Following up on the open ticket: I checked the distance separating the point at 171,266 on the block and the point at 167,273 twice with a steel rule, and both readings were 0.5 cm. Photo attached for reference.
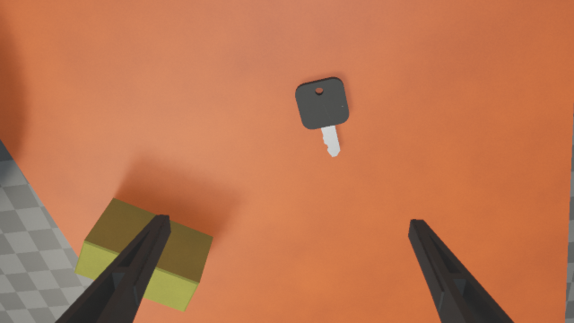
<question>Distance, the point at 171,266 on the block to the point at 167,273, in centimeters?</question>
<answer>0.5</answer>
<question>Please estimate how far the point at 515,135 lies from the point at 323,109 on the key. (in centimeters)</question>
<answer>9.6</answer>
